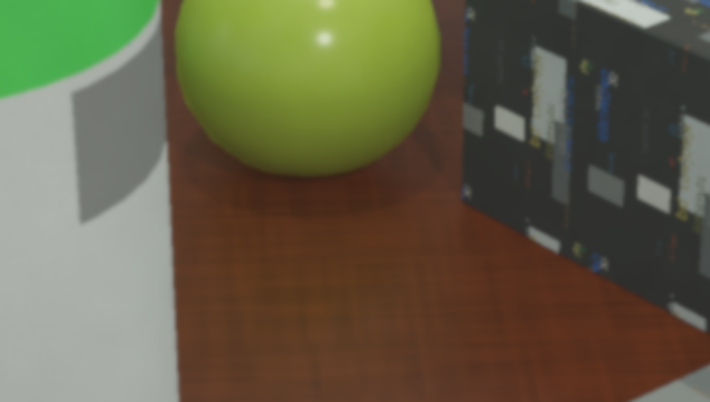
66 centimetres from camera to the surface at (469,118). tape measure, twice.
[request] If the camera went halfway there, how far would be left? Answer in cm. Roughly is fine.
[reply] 33
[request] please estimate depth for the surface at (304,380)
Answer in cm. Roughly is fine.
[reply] 60
